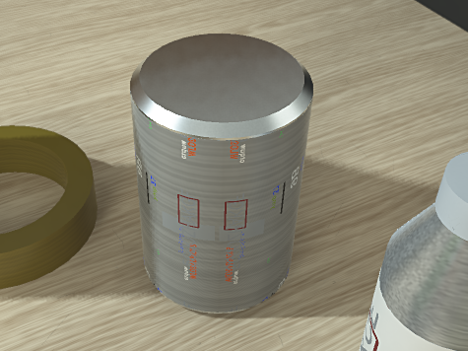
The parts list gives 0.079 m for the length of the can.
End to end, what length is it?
0.079 m

